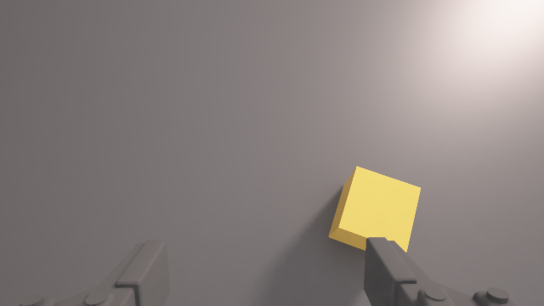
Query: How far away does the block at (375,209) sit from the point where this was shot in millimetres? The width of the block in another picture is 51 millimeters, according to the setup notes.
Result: 222 millimeters
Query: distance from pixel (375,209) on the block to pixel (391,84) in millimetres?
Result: 131 millimeters
